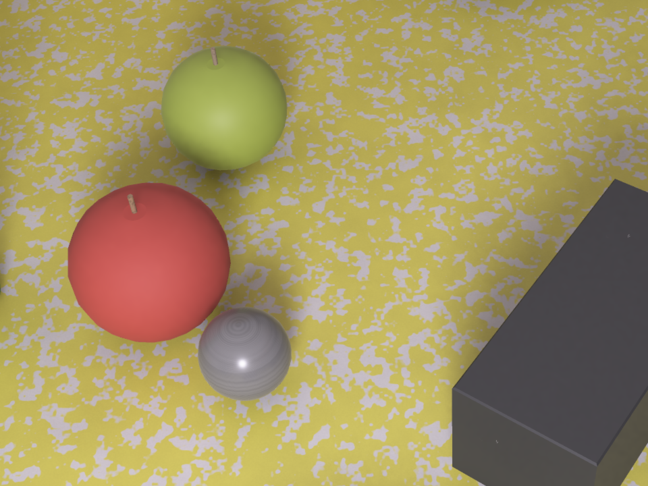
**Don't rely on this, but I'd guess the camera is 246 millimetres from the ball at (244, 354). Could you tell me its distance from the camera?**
524 millimetres

